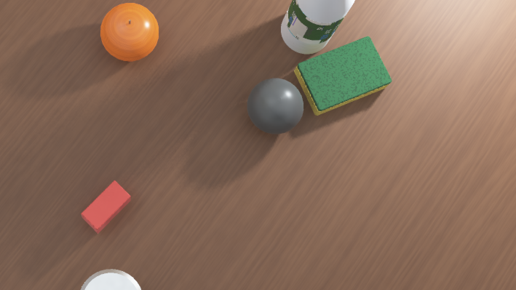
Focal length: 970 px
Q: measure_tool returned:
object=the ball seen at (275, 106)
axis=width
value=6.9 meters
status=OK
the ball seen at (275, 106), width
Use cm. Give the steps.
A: 6.9 meters can't be right, so I'll go by the picture.
Distance from the camera ≈ 109.1 cm
Edge pixels: (250, 94), (300, 118)
Apparent size = √((300 - 250)² + (118 - 94)²) = 55 px
True size = distance from the camera · apparent size / focal length = 109.1 · 55 / 970 = 6.2 cm
